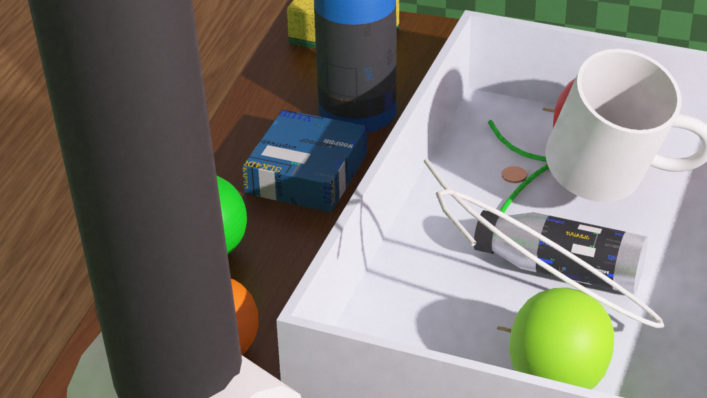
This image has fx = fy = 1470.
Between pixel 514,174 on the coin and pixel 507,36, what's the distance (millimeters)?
about 127 mm
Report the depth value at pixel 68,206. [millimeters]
about 2618 mm
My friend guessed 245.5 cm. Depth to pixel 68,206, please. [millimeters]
about 2618 mm
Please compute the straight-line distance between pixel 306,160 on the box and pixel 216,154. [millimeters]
about 94 mm
